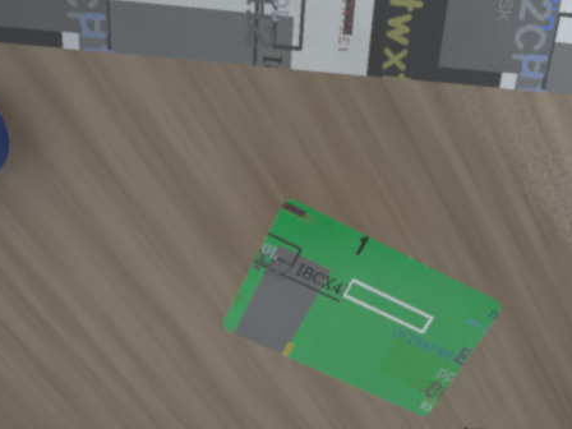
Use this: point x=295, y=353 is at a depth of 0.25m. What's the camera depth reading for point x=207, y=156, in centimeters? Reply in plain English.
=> The camera is 22.7 cm from point x=207, y=156.
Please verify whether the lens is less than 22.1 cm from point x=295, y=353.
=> no
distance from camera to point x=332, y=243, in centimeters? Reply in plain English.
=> The depth is 23.3 cm.
